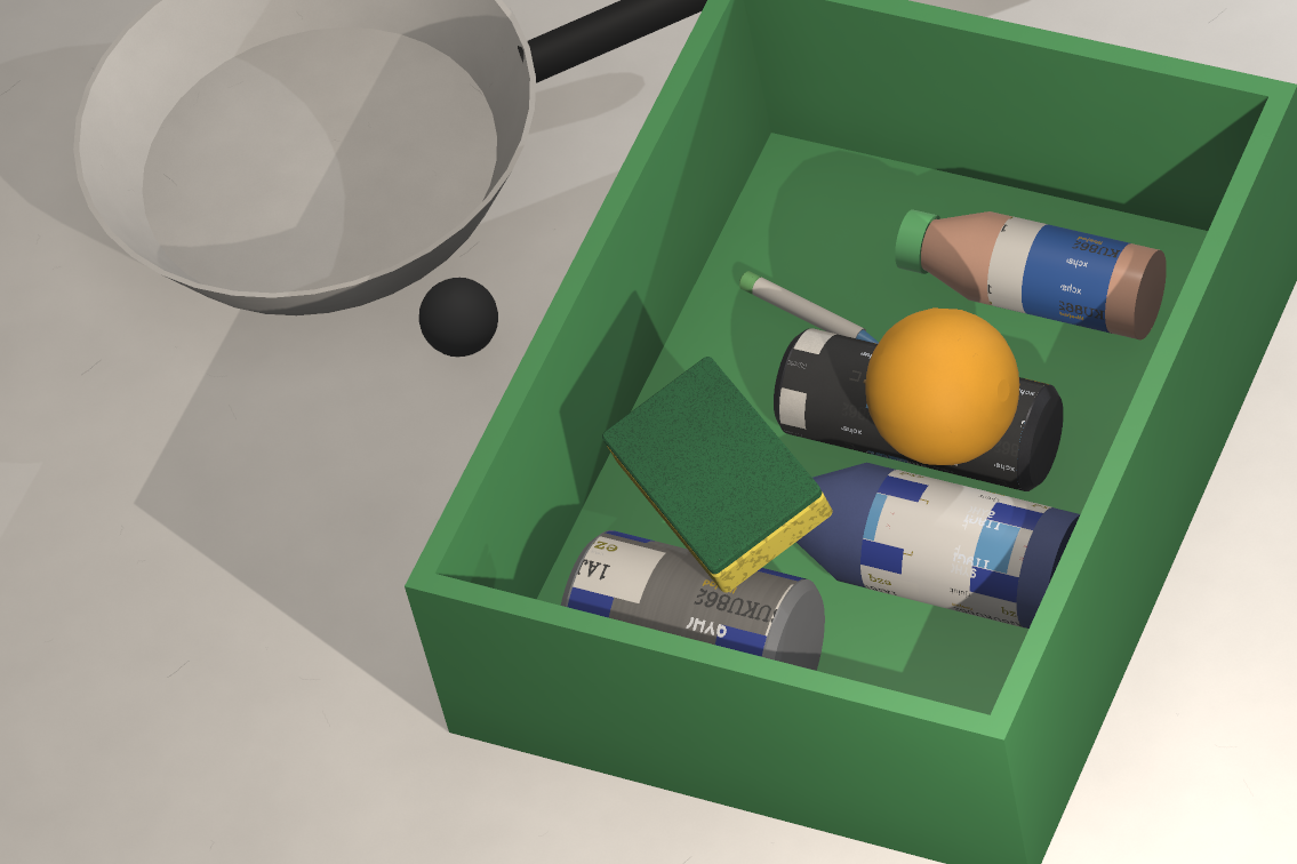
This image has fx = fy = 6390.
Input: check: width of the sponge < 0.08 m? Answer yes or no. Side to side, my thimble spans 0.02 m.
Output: Yes
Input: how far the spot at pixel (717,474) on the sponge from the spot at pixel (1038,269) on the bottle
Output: A string stretched from the spot at pixel (717,474) on the sponge to the spot at pixel (1038,269) on the bottle would measure 0.23 m.
